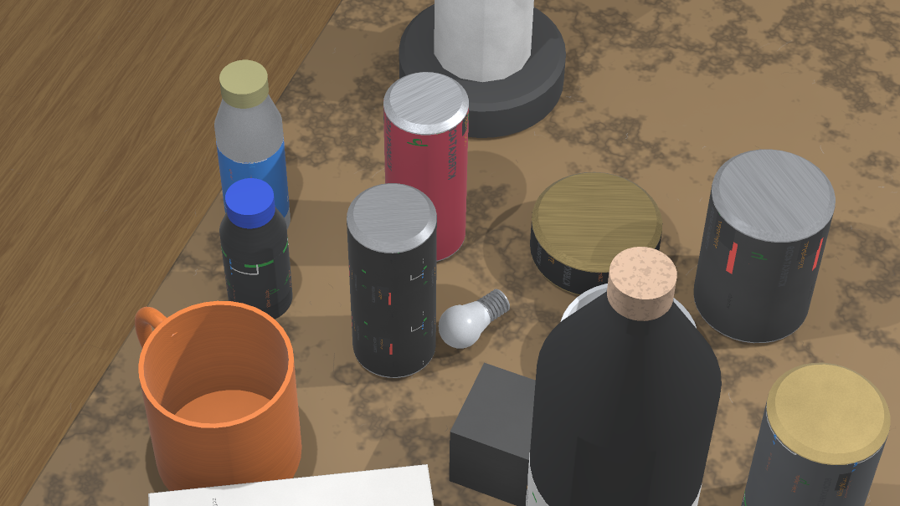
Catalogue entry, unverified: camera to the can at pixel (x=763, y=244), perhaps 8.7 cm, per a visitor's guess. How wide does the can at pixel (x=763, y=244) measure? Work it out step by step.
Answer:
Distance from the camera ≈ 113.7 cm
Edges: (703, 231), (821, 261)
Apparent size = √((821 − 703)² + (261 − 231)²) = 122 px
Focal length ≈ 1860 px
Physical size = distance from the camera × apparent size / focal length = 113.7 × 122 / 1860 = 7.5 cm
